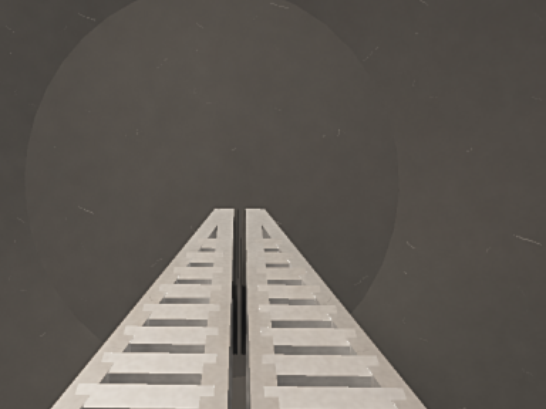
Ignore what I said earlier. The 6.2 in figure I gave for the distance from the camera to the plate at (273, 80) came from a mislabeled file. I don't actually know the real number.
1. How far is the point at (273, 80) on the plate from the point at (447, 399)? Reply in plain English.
The direct distance between the point at (273, 80) on the plate and the point at (447, 399) works out to 3.1 in.
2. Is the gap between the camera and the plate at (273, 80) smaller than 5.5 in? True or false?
True
